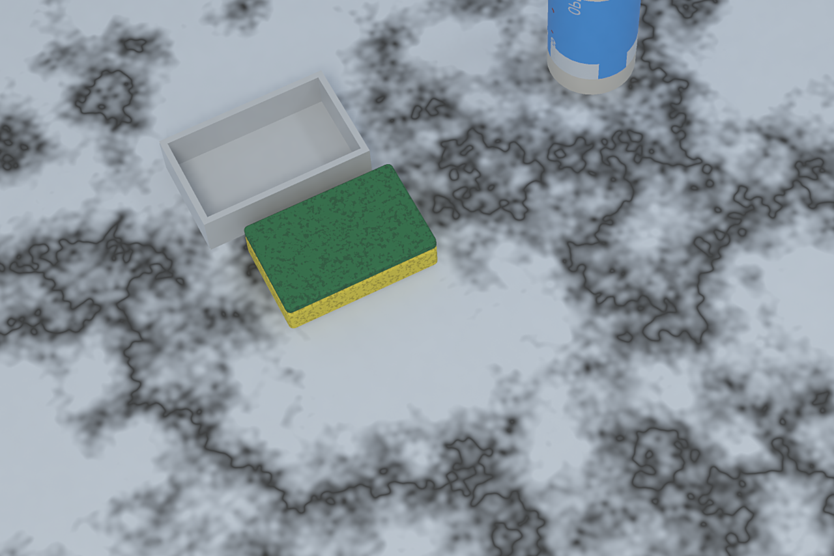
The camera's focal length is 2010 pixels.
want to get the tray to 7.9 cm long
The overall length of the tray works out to 10.2 cm.
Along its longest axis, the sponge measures 9.1 cm.
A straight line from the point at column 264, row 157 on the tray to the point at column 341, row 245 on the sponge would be 8.7 cm long.
